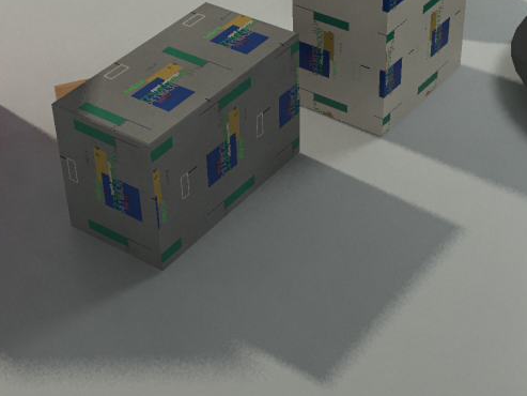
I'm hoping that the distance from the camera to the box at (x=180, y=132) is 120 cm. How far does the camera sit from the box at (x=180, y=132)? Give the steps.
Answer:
Real size ~ 14.8 cm
Endpoints: (71, 219), (287, 30)
Size in the image = sqrt((287 - 71)**2 + (219 - 30)**2) = 287 px
Focal length ~ 1130 px
Distance = focal length * real size / size in the image = 1130 * 14.8 / 287 = 58.3 cm
